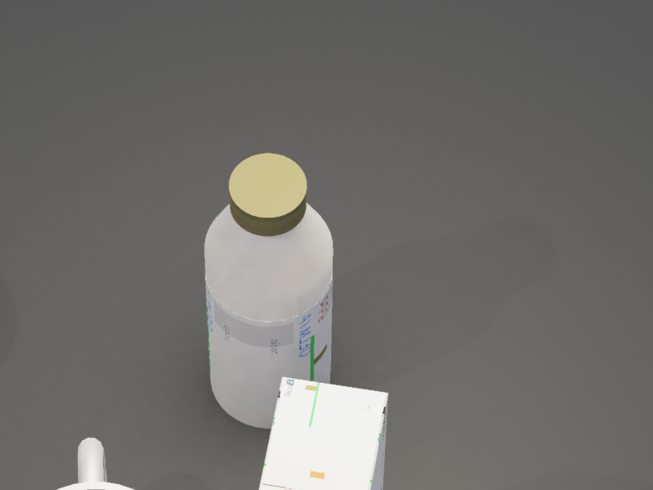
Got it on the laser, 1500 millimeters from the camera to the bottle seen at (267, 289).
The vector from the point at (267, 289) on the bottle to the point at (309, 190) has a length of 213 millimeters.
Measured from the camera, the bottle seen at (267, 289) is 1500 millimeters away.
